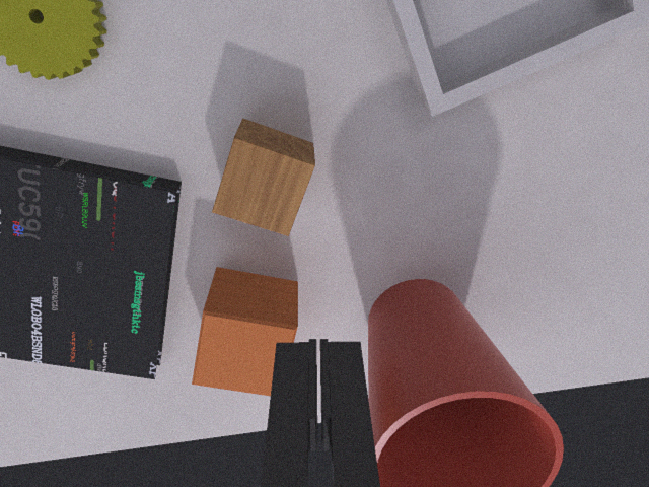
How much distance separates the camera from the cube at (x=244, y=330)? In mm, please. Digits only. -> 244
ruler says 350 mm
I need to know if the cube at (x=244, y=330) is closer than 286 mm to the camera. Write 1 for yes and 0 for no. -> 0
